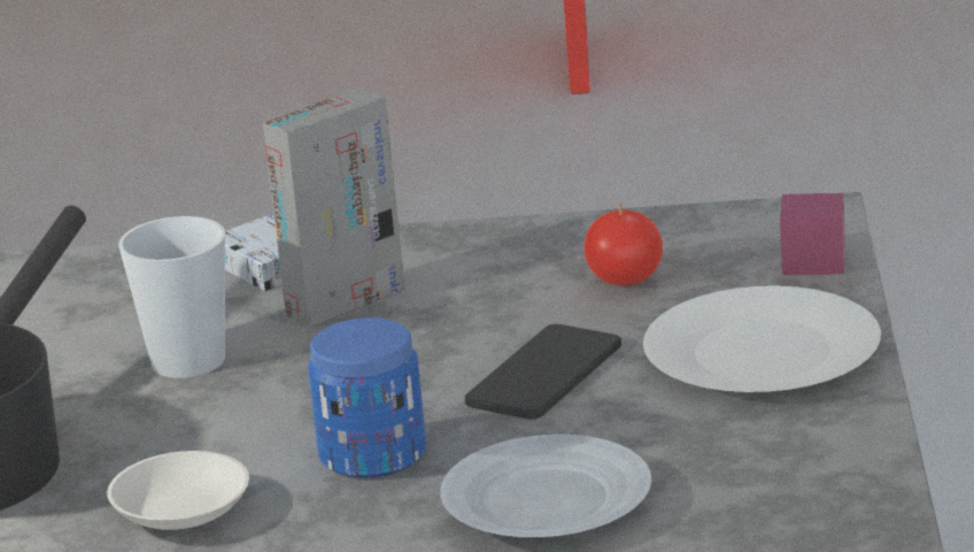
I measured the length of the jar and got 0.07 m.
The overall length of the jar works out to 0.07 m.
